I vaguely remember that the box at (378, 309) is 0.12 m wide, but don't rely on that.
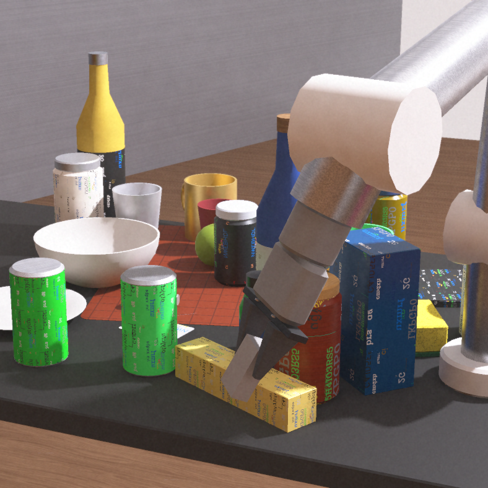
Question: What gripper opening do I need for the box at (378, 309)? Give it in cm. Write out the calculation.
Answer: Distance from the camera: about 135.6 cm
Opposite edges: (342, 309), (417, 313)
Apparent size = sqrt((417 - 342)^2 + (313 - 309)^2) = 75 px
Focal length: about 1180 px
Real size = distance from the camera * apparent size / focal length = 135.6 * 75 / 1180 = 8.6 cm
